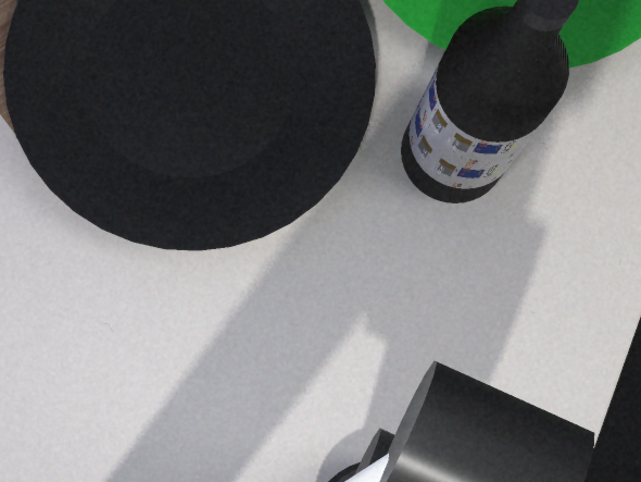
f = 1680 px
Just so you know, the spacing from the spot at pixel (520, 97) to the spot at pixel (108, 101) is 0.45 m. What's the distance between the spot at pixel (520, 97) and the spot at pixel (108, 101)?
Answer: 0.45 m
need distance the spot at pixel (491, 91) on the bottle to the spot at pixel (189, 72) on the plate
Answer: Approx. 0.382 m
